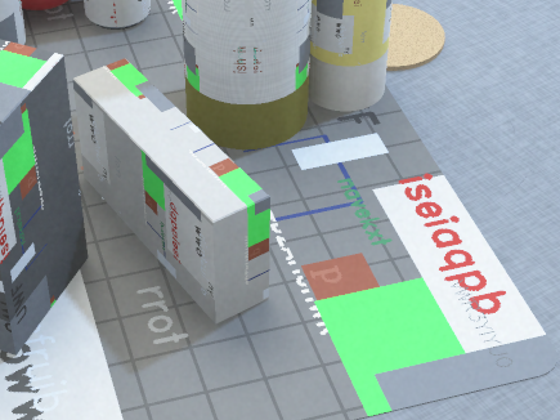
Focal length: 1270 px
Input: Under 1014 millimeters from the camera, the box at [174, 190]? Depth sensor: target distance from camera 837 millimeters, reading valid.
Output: yep
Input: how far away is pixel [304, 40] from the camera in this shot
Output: about 972 millimeters
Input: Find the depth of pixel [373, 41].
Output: about 1008 millimeters
